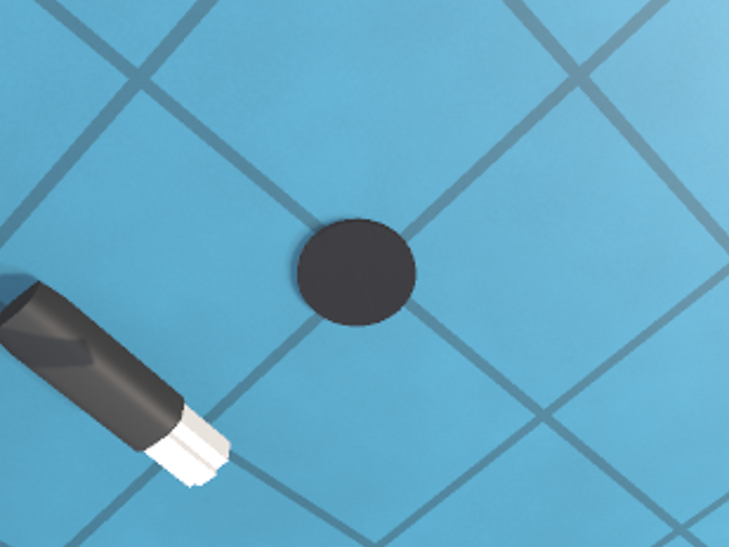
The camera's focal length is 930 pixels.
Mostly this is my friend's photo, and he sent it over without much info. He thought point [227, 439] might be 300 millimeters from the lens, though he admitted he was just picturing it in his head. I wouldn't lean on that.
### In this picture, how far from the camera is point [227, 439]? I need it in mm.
about 217 millimeters

